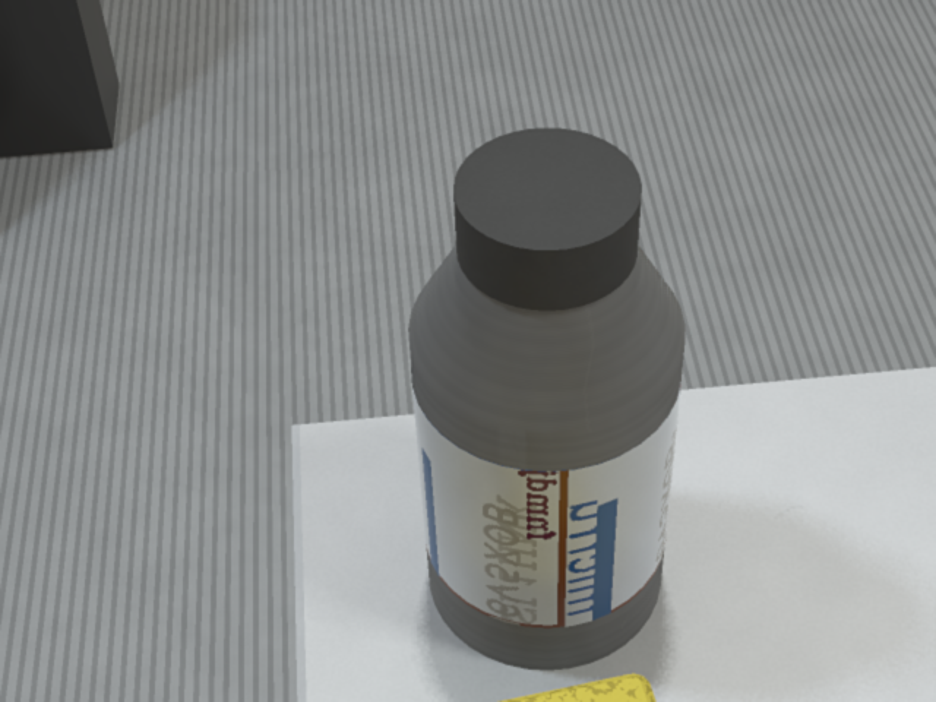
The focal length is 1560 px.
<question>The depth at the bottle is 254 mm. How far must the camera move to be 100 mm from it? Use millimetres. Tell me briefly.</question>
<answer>Going by the figure you gave, it's 154 mm.</answer>
